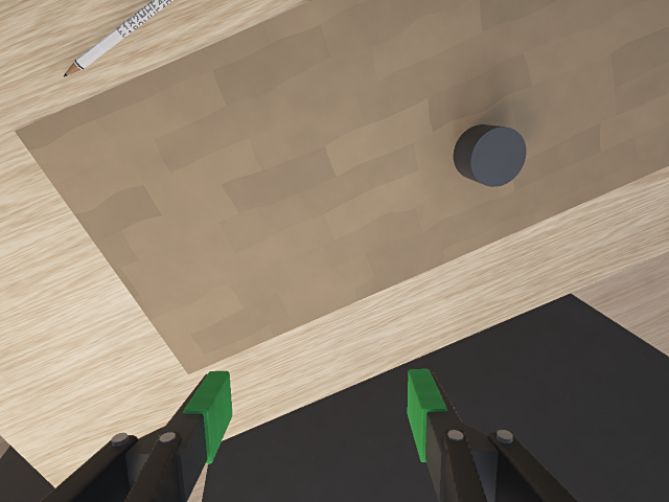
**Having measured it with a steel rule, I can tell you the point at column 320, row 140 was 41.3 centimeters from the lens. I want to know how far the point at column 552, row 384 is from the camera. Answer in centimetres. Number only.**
78.9

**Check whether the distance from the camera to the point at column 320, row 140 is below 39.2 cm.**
No.

